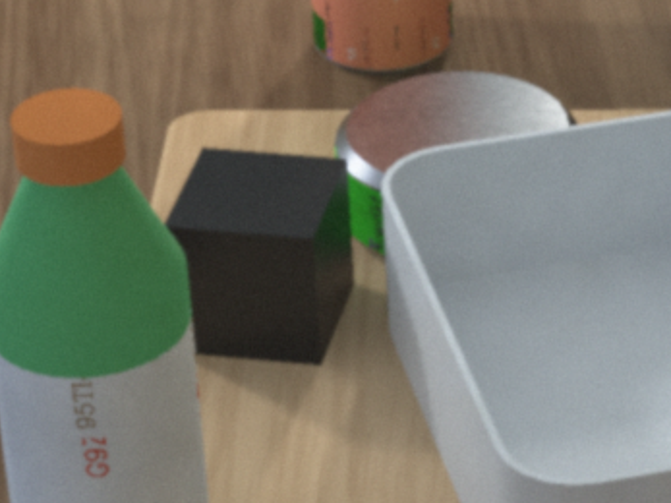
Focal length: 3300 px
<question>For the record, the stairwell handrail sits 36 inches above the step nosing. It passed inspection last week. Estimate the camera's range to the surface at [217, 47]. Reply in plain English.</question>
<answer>The surface at [217, 47] has a depth from the camera of 50.1 inches.</answer>
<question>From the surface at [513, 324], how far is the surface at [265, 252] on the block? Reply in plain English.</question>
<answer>The surface at [265, 252] on the block and the surface at [513, 324] are 3.5 inches apart.</answer>
